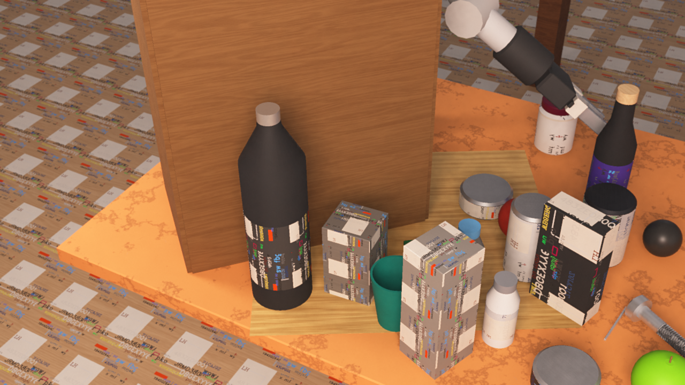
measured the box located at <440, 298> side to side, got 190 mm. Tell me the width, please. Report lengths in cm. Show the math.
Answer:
Real span = 19.0 cm (your figure)
There's nothing to calculate: the width is 19.0 cm.
